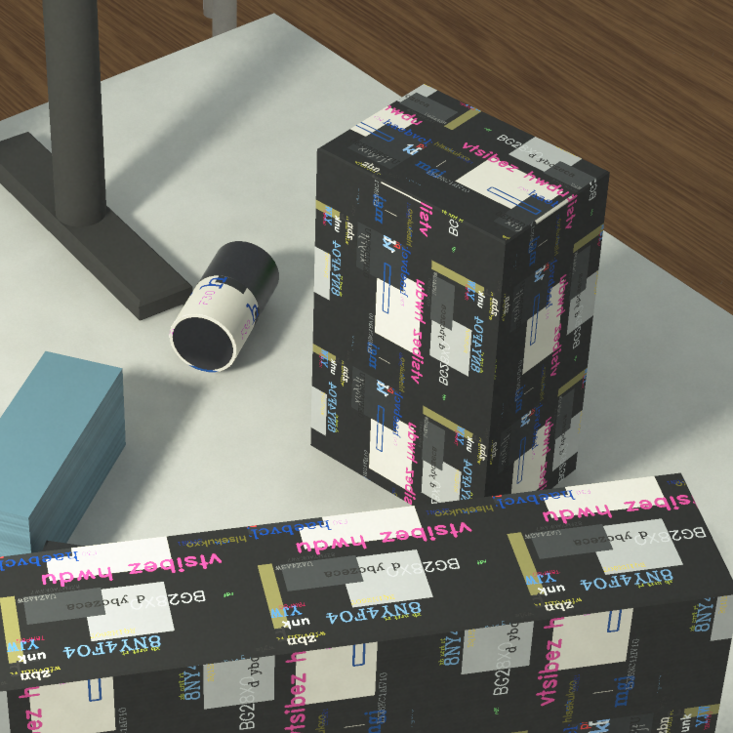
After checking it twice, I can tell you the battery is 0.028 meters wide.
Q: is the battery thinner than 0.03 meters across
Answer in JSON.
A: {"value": true}
